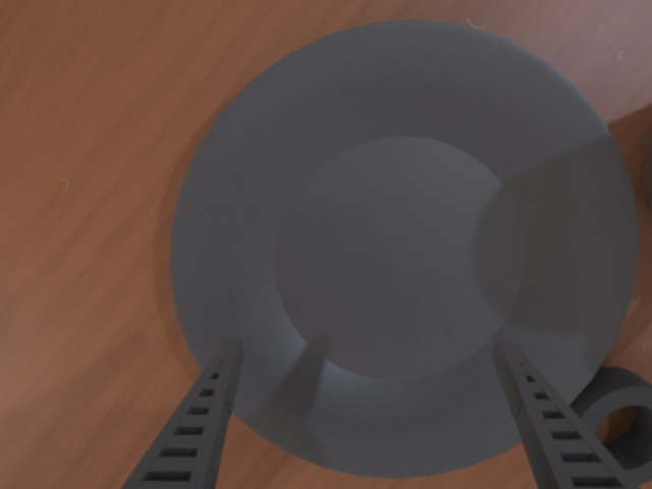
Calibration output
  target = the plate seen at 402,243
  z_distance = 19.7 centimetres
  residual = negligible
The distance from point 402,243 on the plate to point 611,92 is 10.8 centimetres.
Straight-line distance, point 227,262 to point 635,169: 18 centimetres.
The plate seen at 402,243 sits 19.7 centimetres from the camera.
